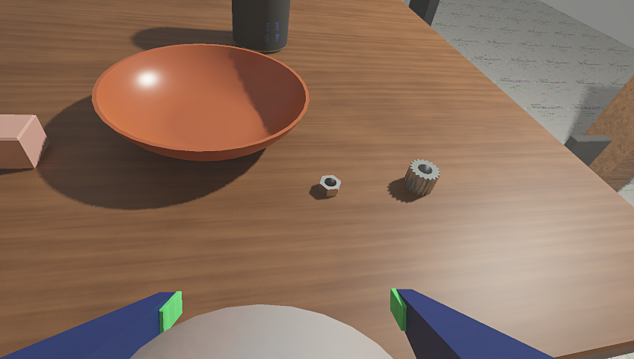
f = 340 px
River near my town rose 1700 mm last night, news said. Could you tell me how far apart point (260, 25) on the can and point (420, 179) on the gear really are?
283 mm

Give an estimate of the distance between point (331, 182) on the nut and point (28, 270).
207 mm

